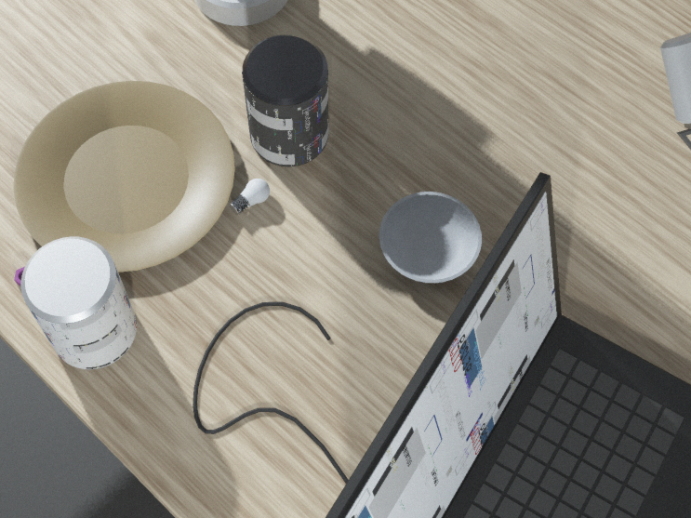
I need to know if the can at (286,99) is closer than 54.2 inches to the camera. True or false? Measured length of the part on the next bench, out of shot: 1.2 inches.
True.
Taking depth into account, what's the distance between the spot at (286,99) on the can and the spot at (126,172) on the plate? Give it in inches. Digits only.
7.3
